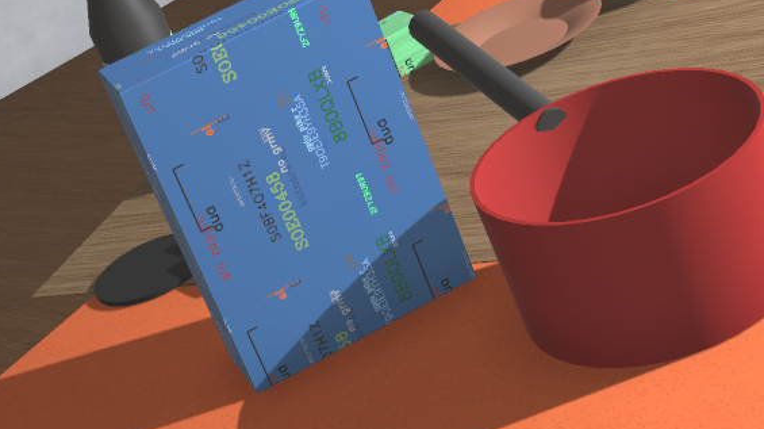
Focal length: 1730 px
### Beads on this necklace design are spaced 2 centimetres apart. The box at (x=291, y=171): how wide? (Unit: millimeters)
Roughly 161 mm.

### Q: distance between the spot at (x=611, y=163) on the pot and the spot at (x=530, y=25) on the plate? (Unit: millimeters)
I get 377 mm.

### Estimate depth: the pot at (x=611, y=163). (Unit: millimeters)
I'd say 1058 mm.

